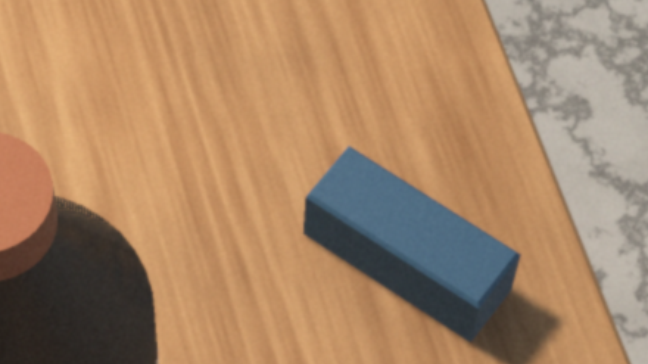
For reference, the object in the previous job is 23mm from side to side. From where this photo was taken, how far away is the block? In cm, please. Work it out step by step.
True size ≈ 3.2 cm
Edge pixels: (381, 285), (435, 202)
Size in pixels = √((435 − 381)² + (285 − 202)²) = 99 px
Focal length ≈ 2090 px
Distance from the camera = focal length × true size ÷ size in pixels = 2090 × 3.2 ÷ 99 = 67.6 cm
